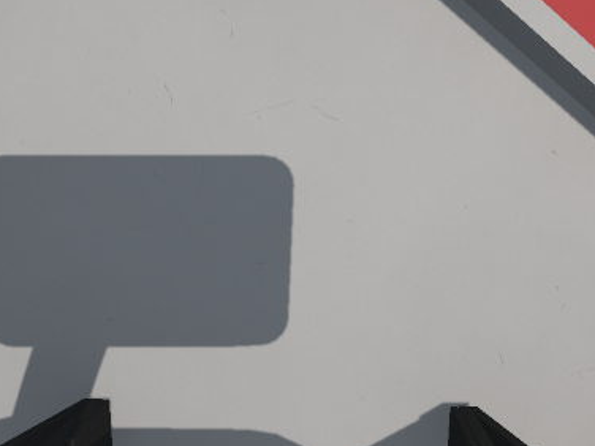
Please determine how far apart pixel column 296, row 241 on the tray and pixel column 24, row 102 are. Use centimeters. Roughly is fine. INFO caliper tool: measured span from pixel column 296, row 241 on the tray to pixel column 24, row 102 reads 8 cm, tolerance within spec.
8 cm
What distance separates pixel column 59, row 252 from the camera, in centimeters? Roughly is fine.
14 cm
